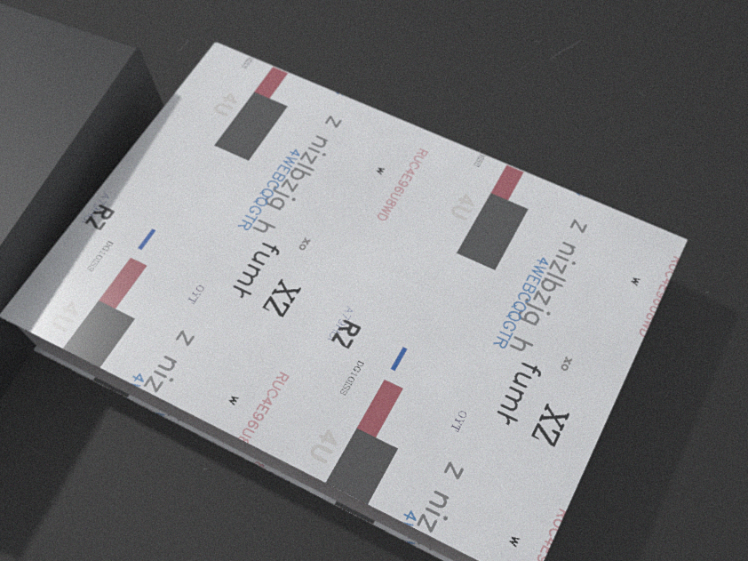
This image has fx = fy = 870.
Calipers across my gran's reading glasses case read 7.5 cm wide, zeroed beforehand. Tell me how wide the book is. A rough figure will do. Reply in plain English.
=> Around 15 cm across.
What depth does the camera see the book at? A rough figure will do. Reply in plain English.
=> I'd say 32 cm.
